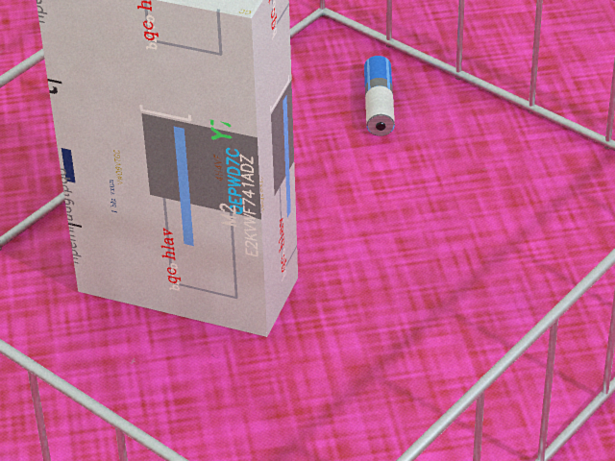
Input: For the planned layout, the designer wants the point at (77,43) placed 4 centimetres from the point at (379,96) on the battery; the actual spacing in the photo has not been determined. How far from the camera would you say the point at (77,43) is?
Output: 75 centimetres
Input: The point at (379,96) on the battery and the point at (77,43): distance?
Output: 23 centimetres
